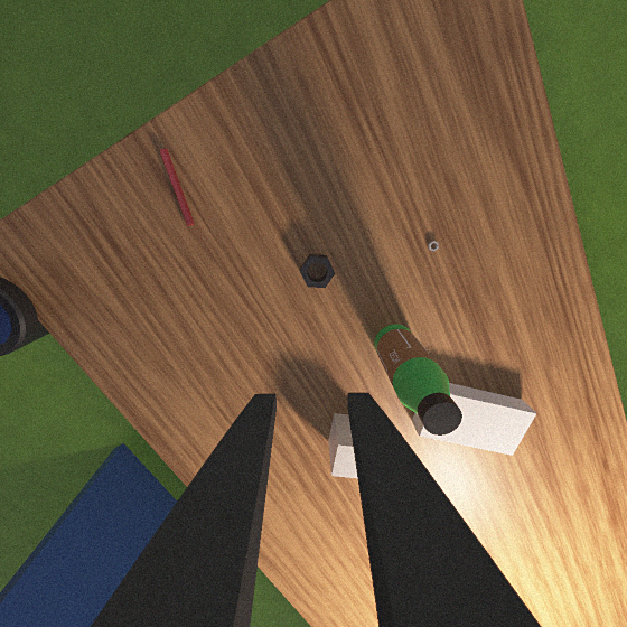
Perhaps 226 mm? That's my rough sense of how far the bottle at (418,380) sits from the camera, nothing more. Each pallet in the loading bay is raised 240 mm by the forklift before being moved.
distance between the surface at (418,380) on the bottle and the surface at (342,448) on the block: 141 mm.
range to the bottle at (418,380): 263 mm.
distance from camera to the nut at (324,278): 335 mm.
